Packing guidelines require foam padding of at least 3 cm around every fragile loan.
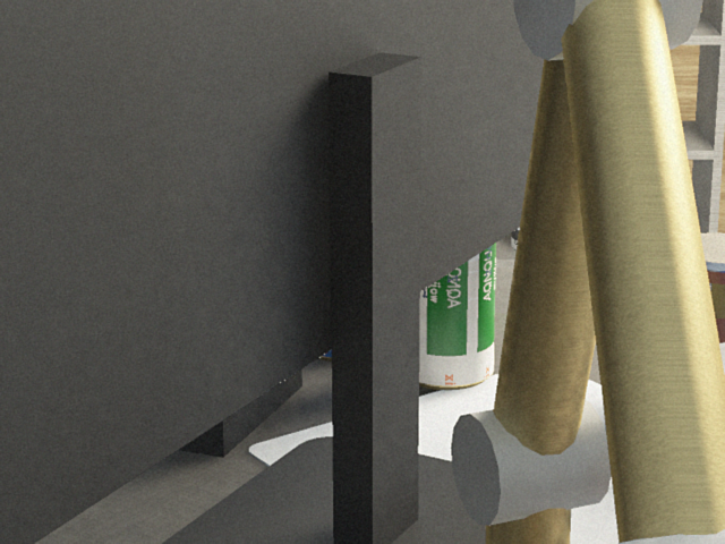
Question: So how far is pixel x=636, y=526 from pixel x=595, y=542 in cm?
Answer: Roughly 45.3 centimeters

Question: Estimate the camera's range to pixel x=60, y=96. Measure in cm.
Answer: Roughly 68.6 centimeters

